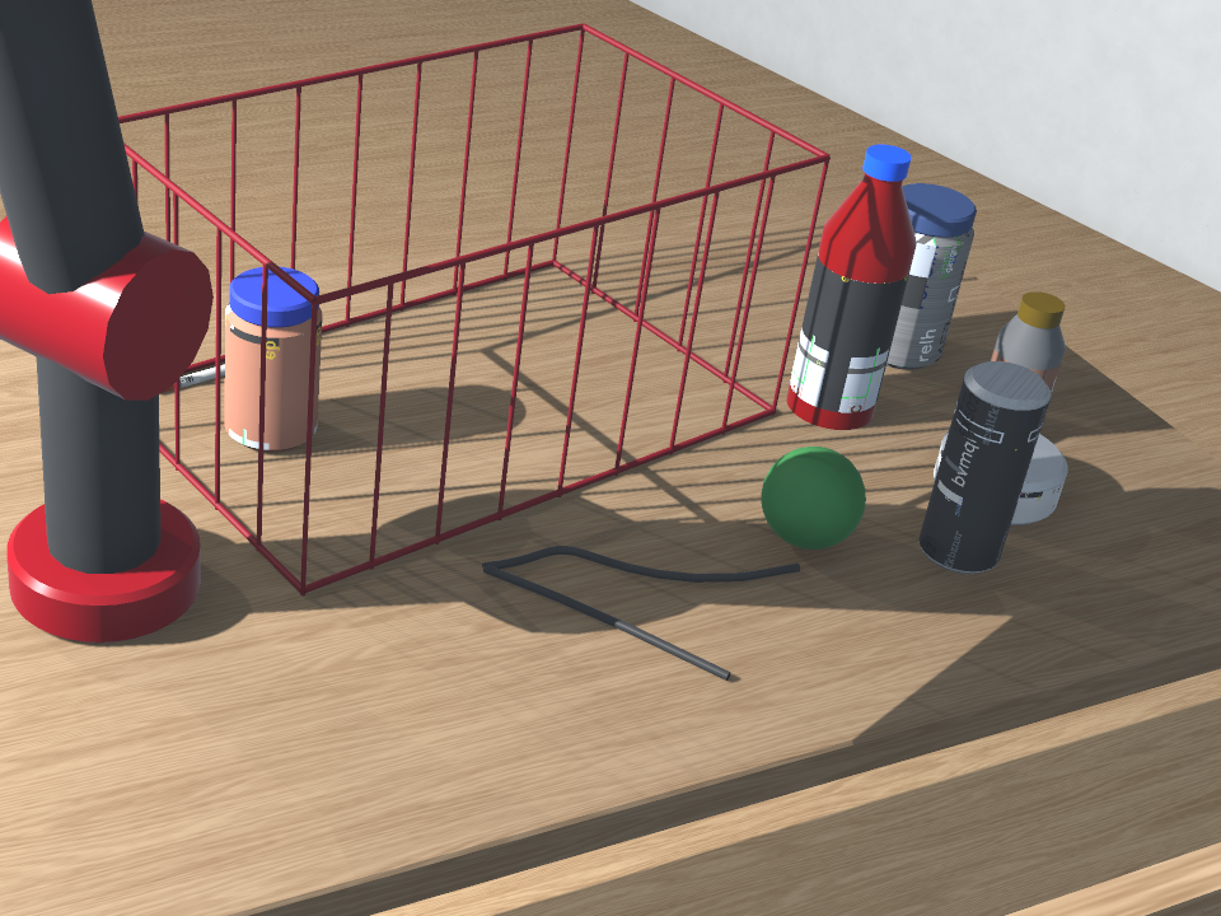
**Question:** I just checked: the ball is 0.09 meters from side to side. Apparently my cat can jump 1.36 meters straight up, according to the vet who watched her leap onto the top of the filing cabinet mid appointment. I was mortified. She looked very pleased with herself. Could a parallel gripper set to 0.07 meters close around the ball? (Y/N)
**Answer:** N

